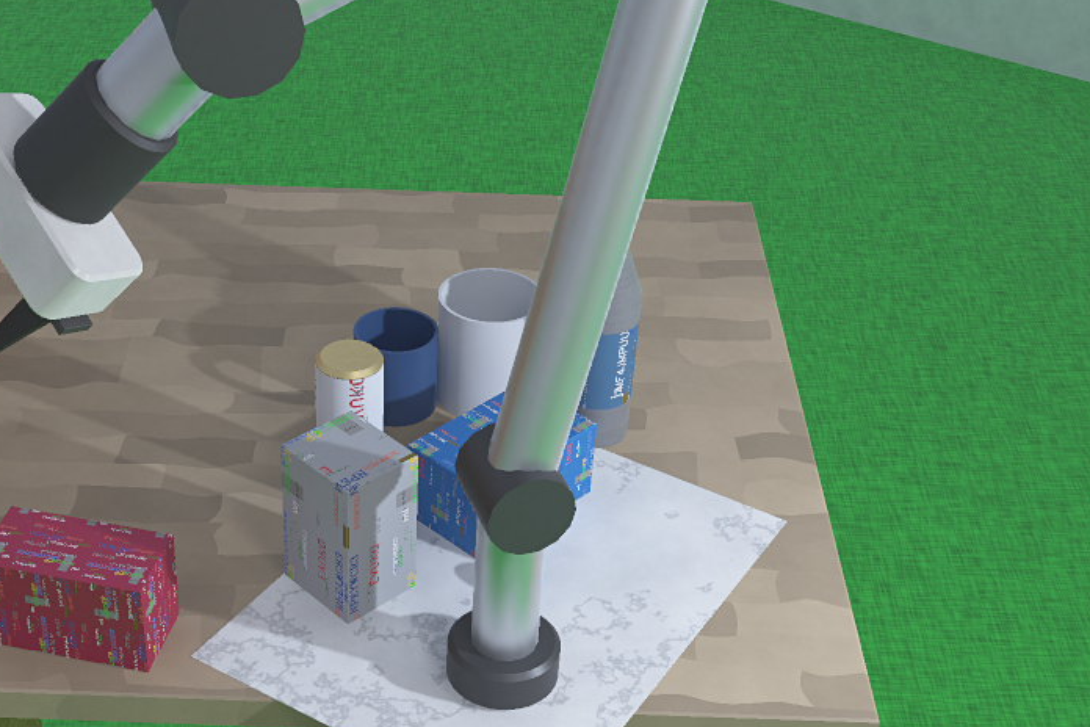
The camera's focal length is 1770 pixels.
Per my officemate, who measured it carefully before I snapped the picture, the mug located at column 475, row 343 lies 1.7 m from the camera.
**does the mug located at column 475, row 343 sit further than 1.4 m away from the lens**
yes

